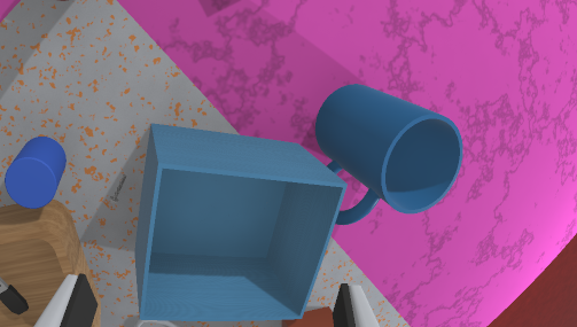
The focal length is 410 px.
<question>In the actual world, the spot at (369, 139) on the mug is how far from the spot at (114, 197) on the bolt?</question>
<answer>18.5 centimeters.</answer>
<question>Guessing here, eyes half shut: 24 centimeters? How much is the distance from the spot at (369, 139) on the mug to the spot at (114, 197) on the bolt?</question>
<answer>18.5 centimeters.</answer>
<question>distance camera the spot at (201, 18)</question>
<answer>26.2 centimeters.</answer>
